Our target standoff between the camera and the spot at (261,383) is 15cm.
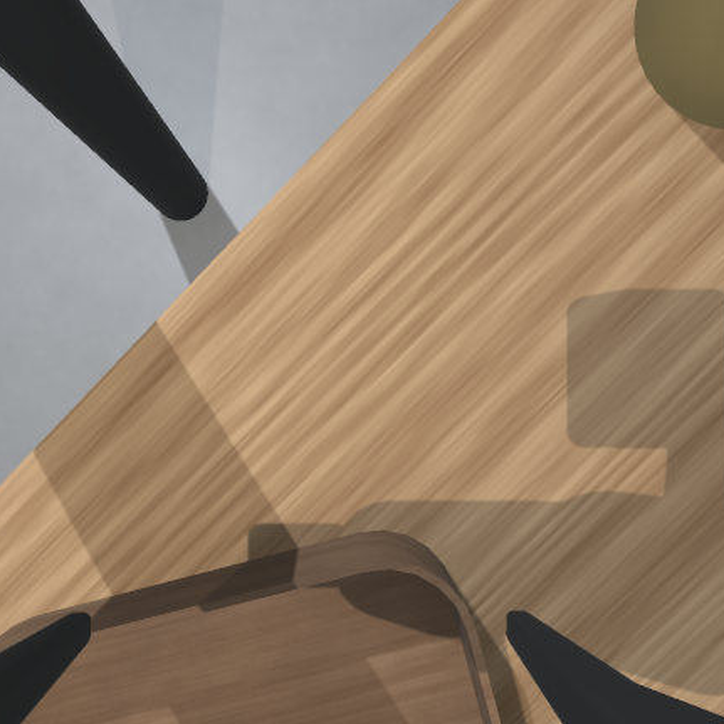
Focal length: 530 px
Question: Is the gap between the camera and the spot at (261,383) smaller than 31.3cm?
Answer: Yes

